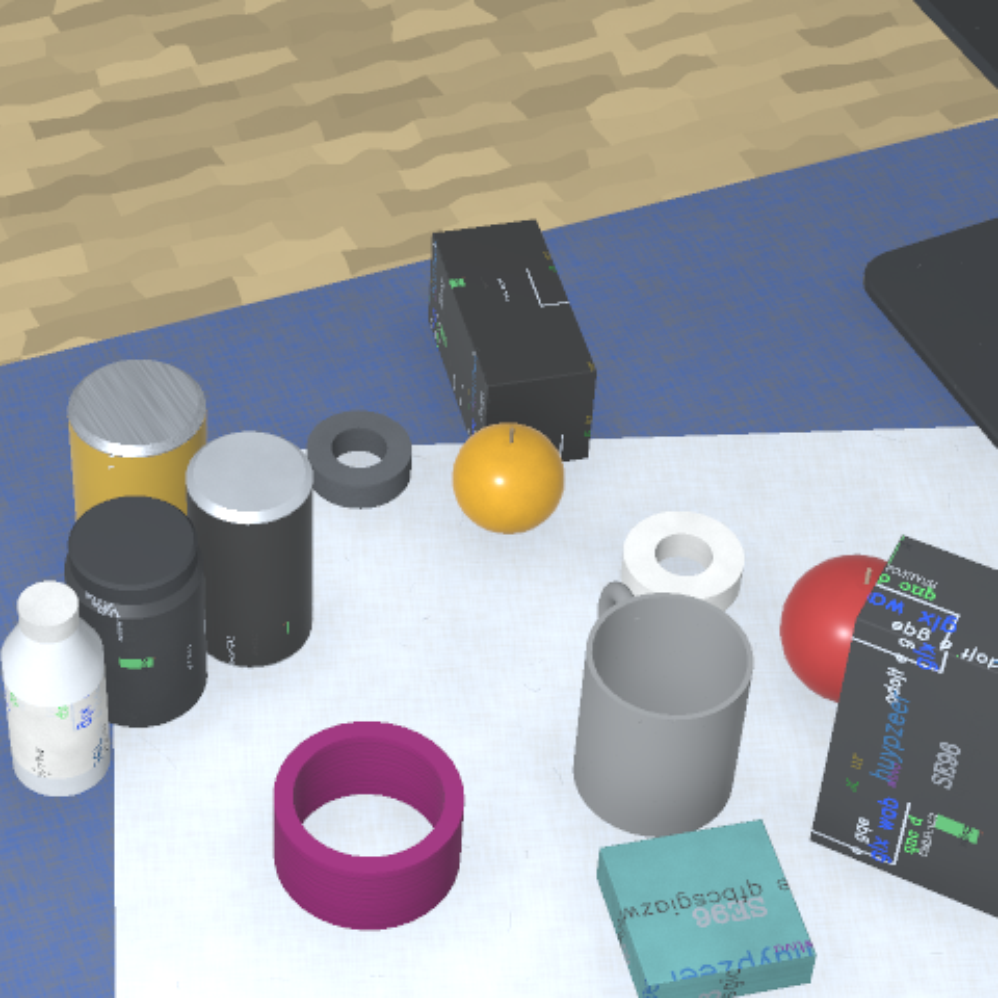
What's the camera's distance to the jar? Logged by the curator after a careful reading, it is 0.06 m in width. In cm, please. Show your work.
True size = 6.0 cm (given)
Edge pixels: (79, 614), (204, 607)
Size in pixels = sqrt((204 - 79)^2 + (614 - 607)^2) = 125 px
Focal length: about 2950 px
Depth = focal length * true size / size in pixels = 2950 * 6.0 / 125 = 141.6 cm
